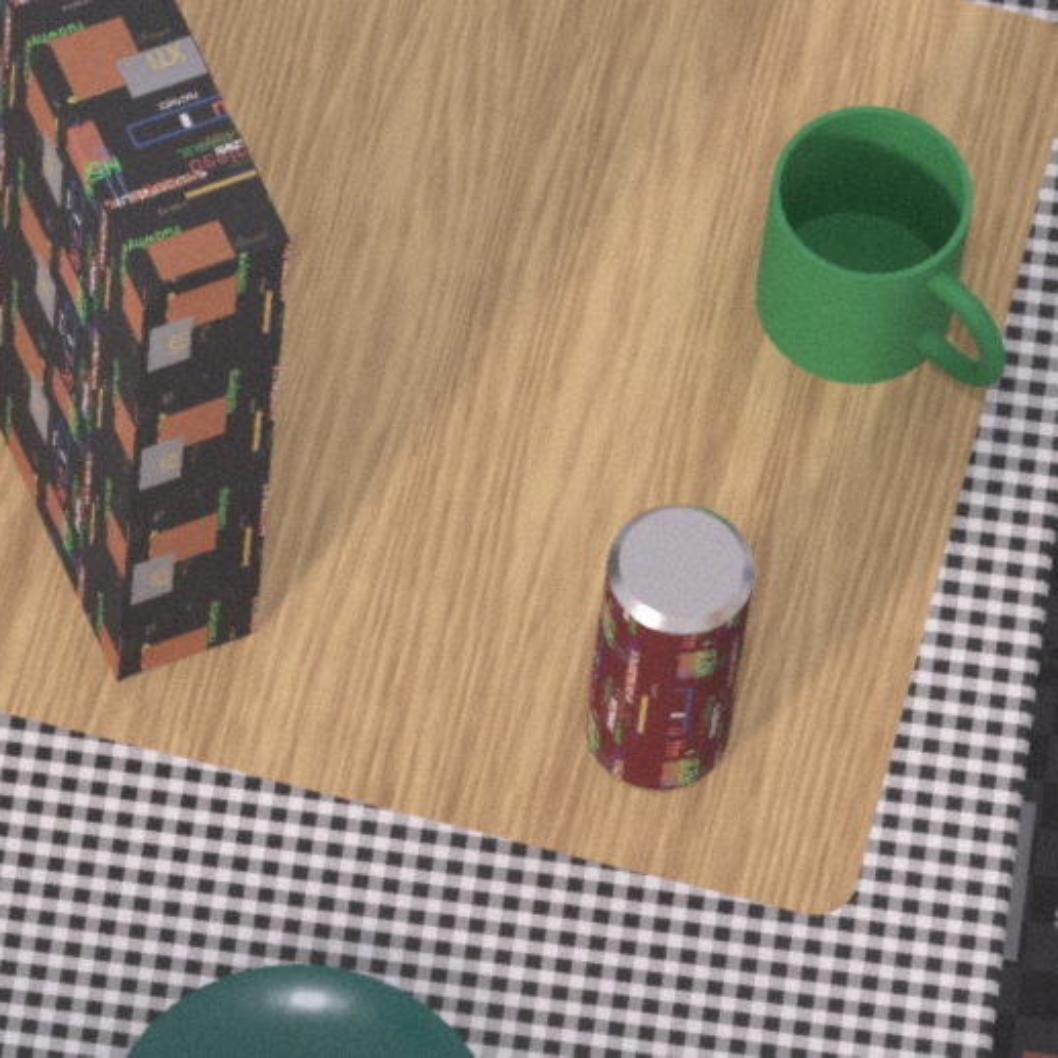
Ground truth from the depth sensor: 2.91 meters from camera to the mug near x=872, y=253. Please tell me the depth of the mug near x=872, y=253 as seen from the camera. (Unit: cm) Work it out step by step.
Distance from the camera ≈ 291.0 cm (given)
There's nothing to calculate: the depth is 291.0 cm.
